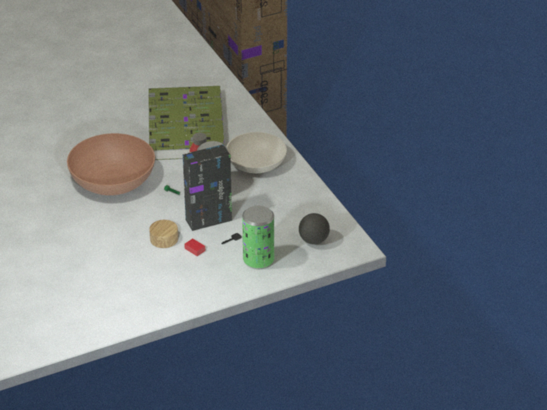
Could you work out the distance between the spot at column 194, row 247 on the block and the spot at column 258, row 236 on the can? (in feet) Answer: Approximately 0.5 feet.
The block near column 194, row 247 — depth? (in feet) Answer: Its depth is about 11.2 feet.
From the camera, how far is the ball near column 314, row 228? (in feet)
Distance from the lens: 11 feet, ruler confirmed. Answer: 11 feet, as you mentioned.
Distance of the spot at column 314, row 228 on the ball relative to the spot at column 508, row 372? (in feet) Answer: It comes to 4.2 feet.
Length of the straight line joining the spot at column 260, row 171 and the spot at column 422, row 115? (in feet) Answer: 6.3 feet
